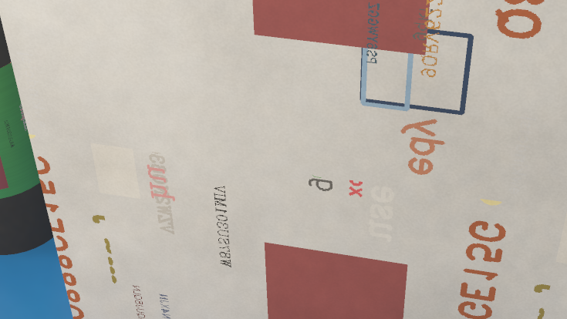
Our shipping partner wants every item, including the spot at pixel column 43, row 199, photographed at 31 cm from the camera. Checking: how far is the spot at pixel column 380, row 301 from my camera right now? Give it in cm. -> 33.8 centimetres
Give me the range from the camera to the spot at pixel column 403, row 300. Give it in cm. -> 33.5 centimetres
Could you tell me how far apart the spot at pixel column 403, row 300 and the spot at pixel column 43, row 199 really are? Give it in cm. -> 25 centimetres
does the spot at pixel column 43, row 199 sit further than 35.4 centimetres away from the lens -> yes
